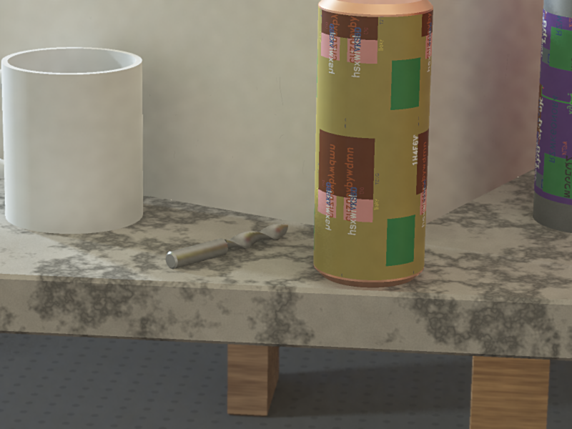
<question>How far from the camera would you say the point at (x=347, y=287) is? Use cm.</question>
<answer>89.6 cm</answer>
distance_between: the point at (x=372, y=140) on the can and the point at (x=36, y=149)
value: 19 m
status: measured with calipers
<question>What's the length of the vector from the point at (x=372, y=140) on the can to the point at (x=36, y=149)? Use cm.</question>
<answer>About 19 cm, going by the photo. Is 19 m a typo?</answer>
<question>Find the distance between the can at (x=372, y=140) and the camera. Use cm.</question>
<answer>87.2 cm</answer>
